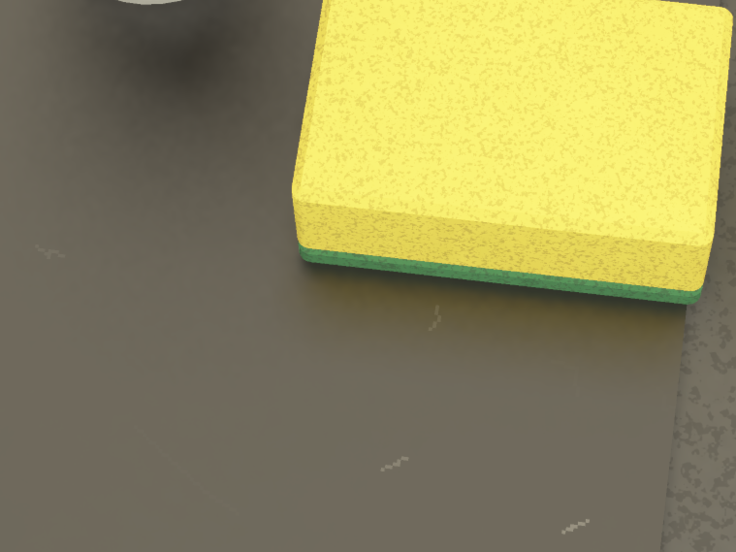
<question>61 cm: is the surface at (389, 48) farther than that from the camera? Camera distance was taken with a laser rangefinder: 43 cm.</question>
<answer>nope</answer>
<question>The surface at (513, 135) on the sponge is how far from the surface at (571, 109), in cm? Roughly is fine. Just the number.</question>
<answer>1</answer>
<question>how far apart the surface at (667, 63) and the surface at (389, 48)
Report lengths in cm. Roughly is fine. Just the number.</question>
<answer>5</answer>
